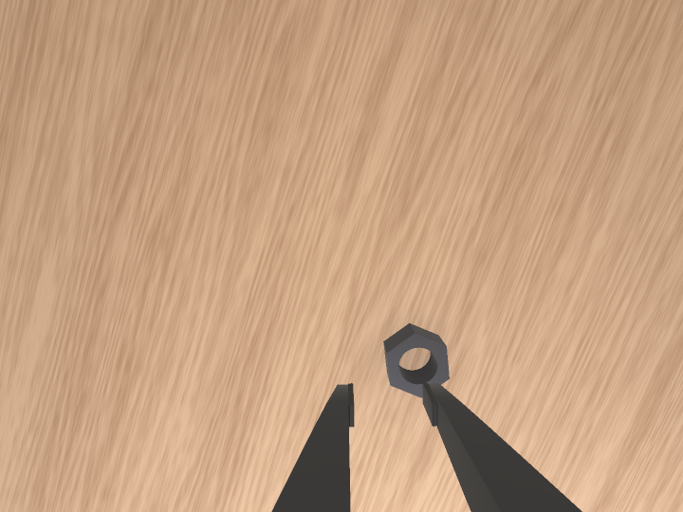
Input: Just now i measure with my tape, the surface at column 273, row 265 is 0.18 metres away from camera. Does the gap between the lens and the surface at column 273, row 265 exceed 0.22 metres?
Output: no
